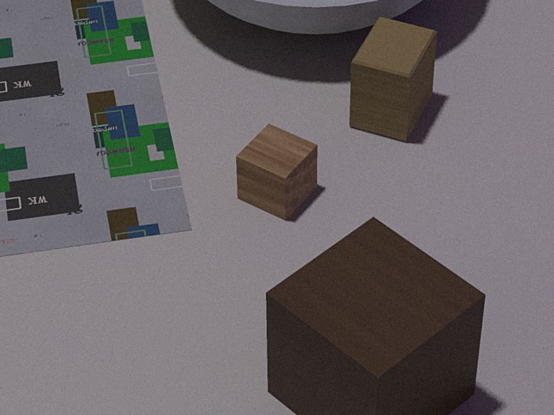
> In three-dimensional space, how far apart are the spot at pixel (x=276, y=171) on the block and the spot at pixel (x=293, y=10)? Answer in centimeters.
9 cm
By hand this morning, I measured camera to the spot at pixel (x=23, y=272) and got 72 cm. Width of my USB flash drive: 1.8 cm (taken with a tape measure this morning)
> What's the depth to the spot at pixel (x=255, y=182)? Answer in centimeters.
74 cm
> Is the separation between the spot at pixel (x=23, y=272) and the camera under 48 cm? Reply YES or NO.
NO
